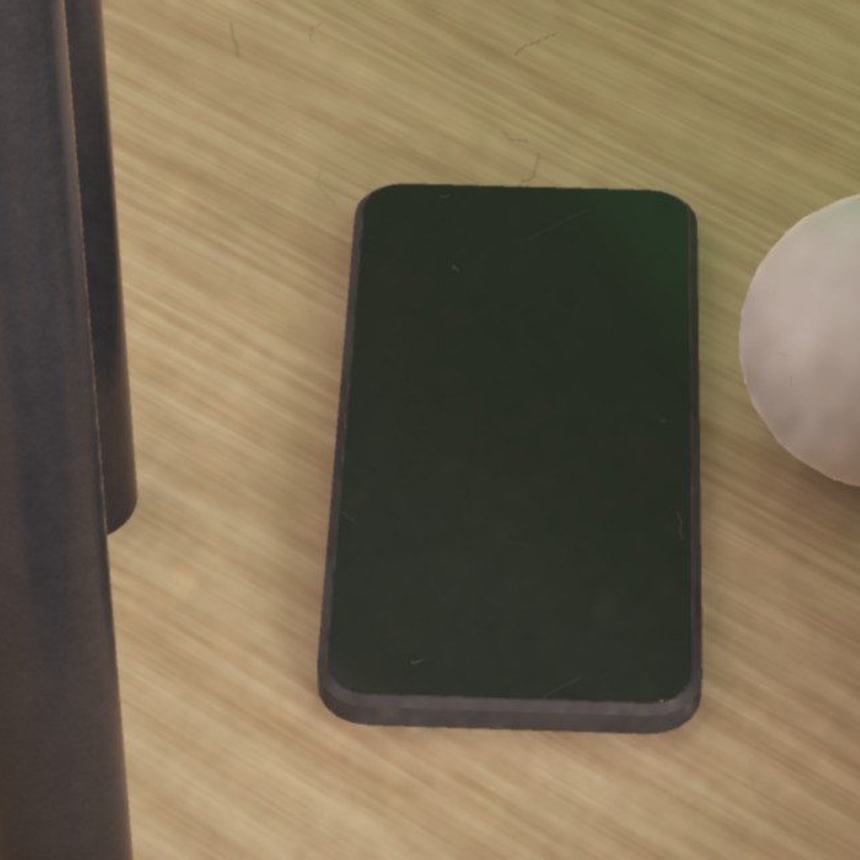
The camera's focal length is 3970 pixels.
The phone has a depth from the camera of 0.76 m.
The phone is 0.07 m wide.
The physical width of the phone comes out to 0.07 m.
